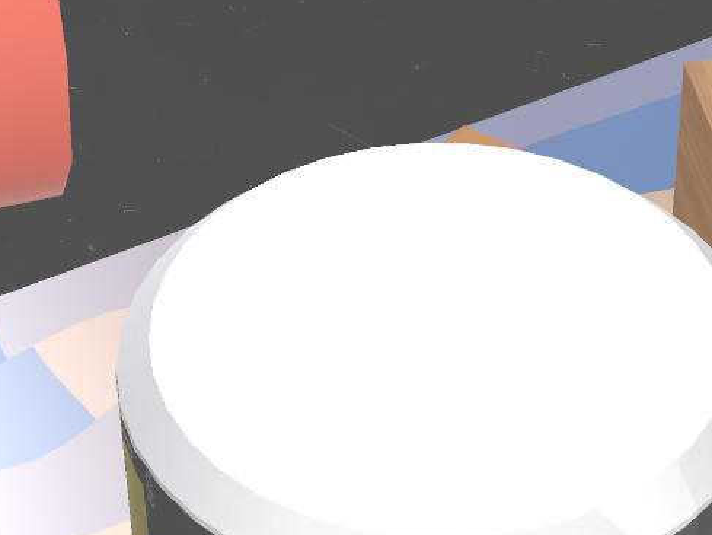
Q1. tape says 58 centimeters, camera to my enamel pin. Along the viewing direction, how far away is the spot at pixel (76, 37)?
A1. about 196 centimeters

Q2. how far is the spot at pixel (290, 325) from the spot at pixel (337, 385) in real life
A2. about 1 centimeter

